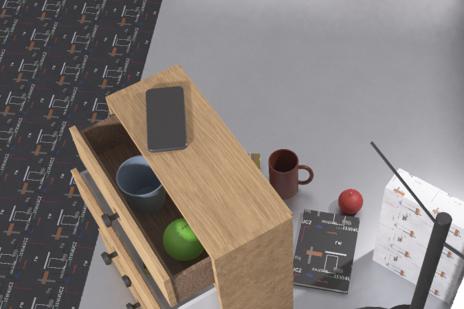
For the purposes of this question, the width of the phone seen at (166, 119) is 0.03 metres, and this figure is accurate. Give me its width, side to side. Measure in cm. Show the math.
Real size = 3.0 cm (as stated)
There's nothing to calculate: the width is 3.0 cm.
